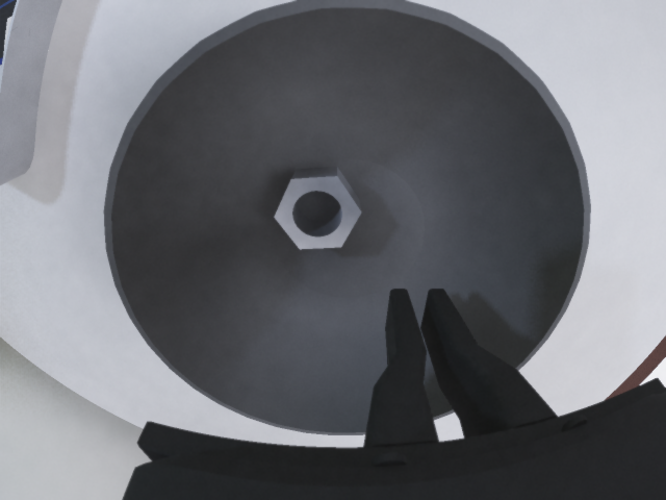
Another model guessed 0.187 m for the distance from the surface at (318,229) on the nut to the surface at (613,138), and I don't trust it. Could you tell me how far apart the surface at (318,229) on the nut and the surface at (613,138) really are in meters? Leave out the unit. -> 0.15
